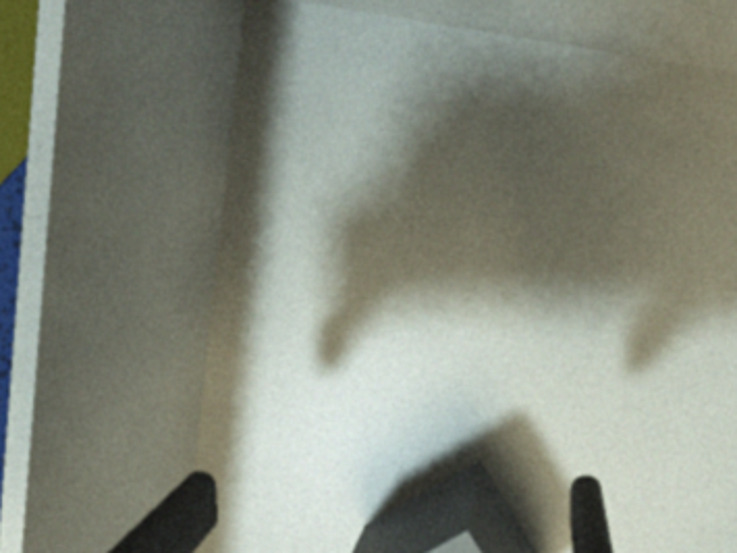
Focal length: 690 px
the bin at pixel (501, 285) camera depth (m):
0.22
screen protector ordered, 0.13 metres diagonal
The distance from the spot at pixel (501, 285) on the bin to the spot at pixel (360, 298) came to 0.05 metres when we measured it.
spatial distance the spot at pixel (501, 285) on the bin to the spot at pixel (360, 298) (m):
0.05
